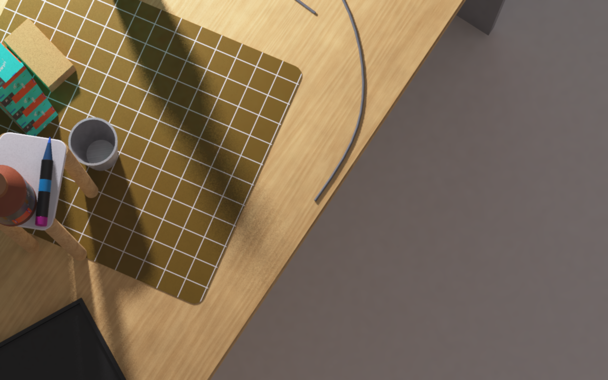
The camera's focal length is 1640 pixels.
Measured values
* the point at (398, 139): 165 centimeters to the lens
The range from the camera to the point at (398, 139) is 165 centimeters.
